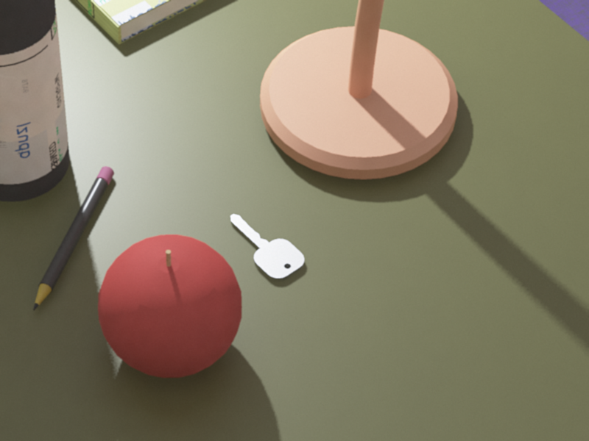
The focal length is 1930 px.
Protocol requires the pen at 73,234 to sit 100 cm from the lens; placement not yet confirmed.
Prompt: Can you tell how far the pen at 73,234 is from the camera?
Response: 104.8 cm

